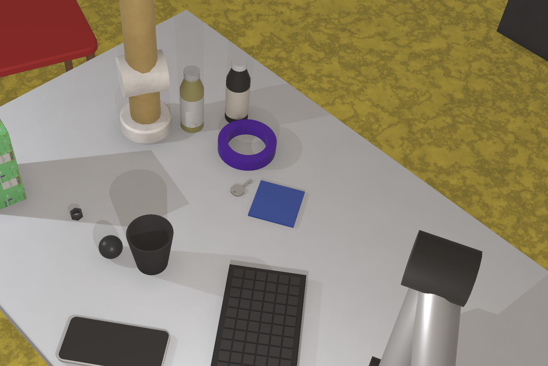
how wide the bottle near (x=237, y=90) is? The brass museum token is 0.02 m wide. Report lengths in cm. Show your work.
Distance from the camera ≈ 141.3 cm
Edges: (225, 88), (249, 89)
Size in pixels = √((249 - 225)² + (89 - 88)²) = 24 px
Focal length ≈ 740 px
Actual size = distance from the camera · size in pixels / focal length = 141.3 · 24 / 740 = 4.6 cm
